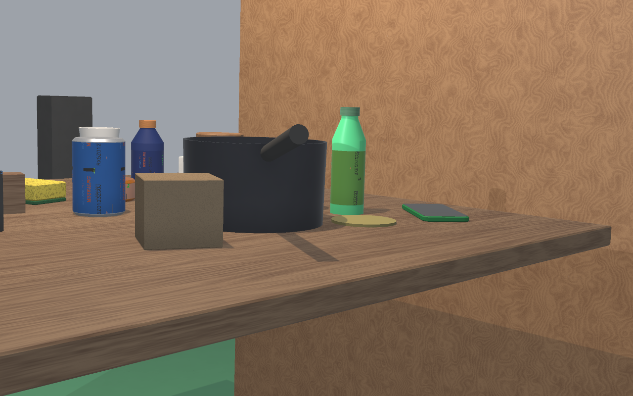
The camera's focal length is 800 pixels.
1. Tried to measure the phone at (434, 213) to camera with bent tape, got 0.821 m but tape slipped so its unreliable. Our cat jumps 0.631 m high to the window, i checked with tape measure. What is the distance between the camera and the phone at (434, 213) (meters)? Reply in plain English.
Around 1.204 m.
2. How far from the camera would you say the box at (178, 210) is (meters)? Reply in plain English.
Somewhere near 0.896 m.
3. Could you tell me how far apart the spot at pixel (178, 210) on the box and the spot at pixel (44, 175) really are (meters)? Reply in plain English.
Around 1.929 m.
